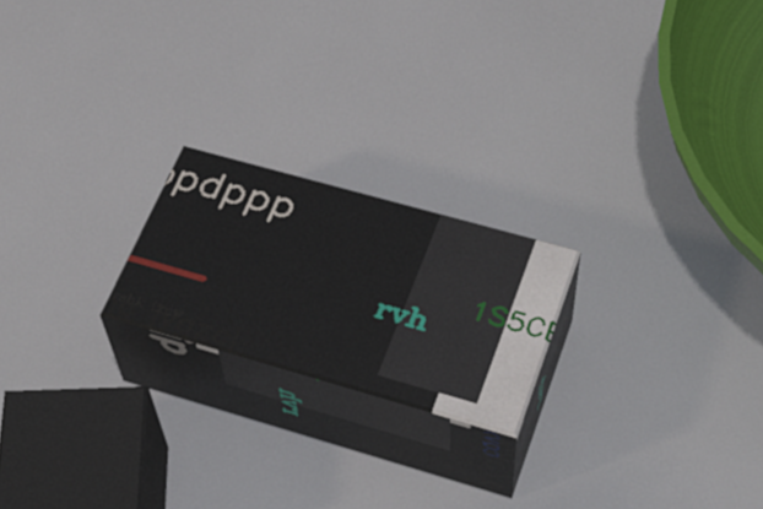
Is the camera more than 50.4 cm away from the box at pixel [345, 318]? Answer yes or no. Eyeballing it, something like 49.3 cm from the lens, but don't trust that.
No.
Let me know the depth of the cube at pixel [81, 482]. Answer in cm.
38.5 cm.
